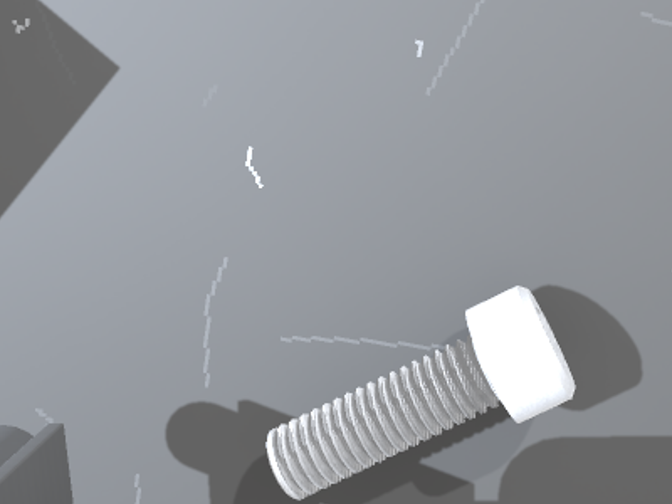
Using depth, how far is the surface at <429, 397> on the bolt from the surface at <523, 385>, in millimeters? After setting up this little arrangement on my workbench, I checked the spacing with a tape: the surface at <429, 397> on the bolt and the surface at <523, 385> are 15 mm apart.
Using the given value, 15 mm.

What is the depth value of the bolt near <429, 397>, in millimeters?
The camera is 130 mm from the bolt near <429, 397>.

